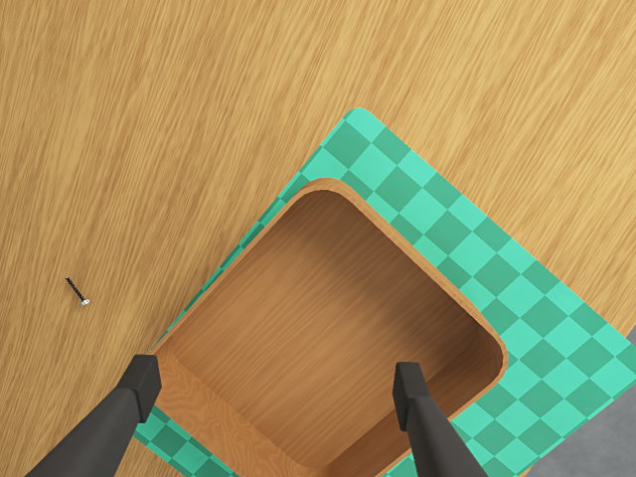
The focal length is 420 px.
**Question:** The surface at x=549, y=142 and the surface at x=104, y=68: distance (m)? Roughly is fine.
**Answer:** 0.3

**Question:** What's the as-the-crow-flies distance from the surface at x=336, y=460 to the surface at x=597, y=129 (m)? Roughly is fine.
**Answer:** 0.3

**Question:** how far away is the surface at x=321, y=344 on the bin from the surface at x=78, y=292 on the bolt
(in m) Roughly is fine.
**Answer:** 0.19

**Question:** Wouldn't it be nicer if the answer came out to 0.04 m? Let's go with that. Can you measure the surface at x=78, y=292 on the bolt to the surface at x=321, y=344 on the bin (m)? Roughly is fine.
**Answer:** 0.19

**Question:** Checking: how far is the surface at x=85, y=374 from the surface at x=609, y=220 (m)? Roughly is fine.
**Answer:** 0.41

